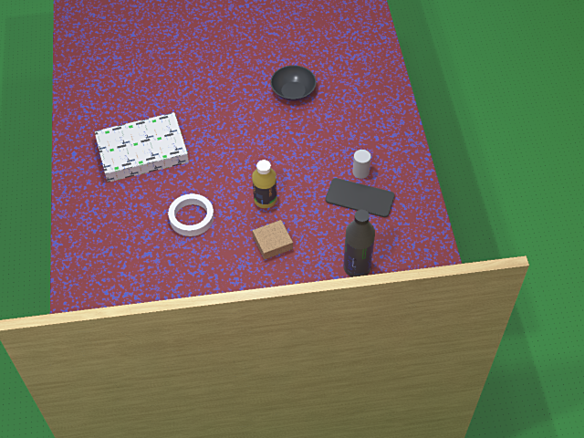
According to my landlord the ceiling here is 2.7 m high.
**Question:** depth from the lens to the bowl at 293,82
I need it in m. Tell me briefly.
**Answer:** Roughly 2.4 m.

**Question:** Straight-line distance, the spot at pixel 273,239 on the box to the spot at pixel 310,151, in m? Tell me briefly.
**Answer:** Looks like 0.29 m.

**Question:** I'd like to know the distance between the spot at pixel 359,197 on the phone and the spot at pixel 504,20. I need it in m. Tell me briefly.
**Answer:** Approximately 1.51 m.

